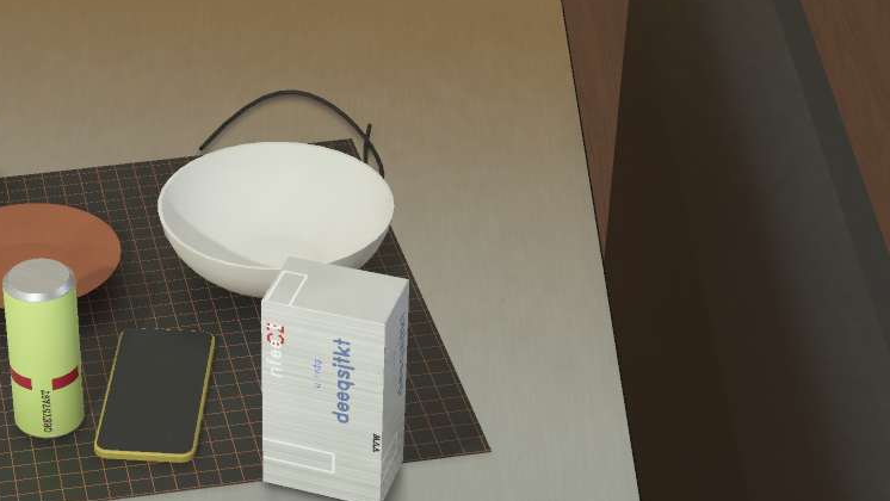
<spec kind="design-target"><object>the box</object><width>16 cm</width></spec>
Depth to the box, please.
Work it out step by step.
Physical size ≈ 10.0 cm
Opposite edges: (262, 379), (404, 384)
Size in the image = sqrt((404 - 262)^2 + (384 - 379)^2) = 142 px
Focal length ≈ 2200 px
Distance = focal length * physical size / size in the image = 2200 * 10.0 / 142 = 154.9 cm
